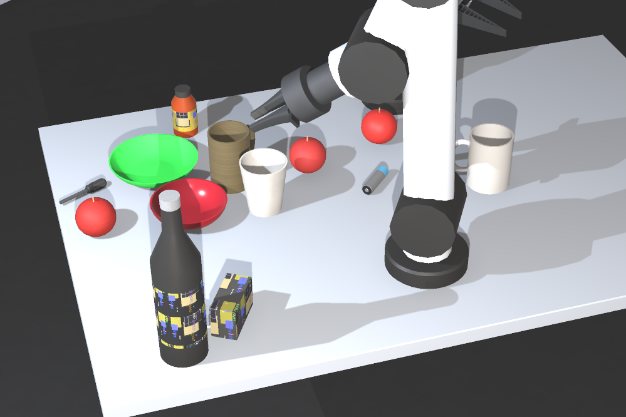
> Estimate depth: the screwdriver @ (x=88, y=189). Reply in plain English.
Close to 2.31m.
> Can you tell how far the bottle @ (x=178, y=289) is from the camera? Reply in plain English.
Looks like 1.85m.
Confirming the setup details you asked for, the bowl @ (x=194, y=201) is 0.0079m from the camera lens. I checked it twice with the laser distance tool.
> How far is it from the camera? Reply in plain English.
About 2.28m, going by the photo. Is 0.0079m a typo?
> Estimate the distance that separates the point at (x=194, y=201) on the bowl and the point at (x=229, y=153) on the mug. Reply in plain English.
Close to 0.11m.
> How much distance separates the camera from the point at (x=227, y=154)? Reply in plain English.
2.26m, roughly.
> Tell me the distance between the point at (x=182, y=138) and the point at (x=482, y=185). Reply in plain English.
They're about 0.57m apart.
